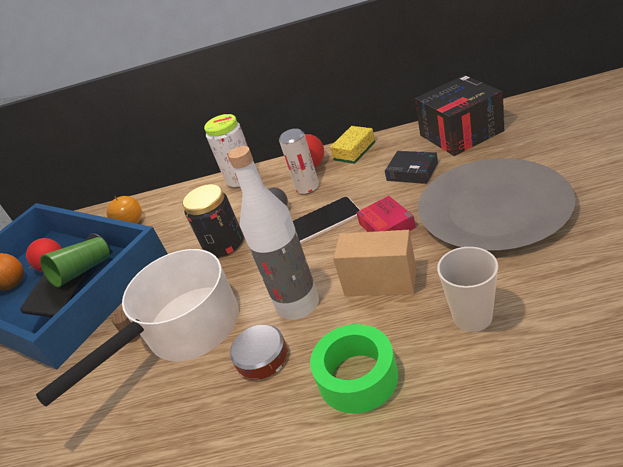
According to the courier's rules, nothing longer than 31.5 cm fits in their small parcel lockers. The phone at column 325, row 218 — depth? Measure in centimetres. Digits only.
107.3
